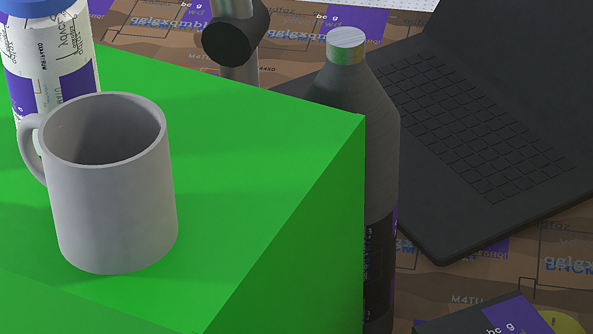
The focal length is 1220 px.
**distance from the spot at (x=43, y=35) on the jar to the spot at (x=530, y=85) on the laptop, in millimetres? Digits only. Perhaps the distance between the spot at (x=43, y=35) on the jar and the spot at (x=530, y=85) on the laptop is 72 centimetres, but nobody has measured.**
703

